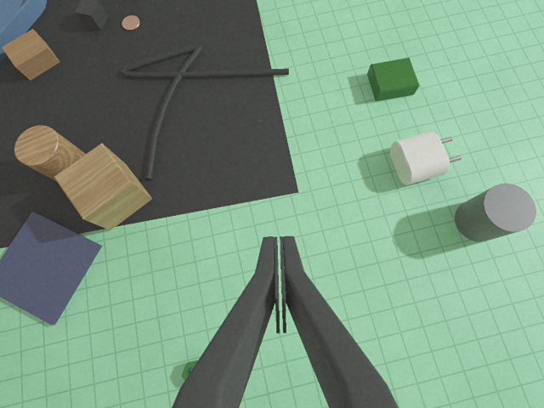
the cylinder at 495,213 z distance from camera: 9.8 inches
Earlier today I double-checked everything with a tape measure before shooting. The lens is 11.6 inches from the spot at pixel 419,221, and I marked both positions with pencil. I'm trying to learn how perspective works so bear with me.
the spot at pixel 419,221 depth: 11.6 inches
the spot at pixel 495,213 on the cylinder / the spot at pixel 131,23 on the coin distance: 15.4 inches
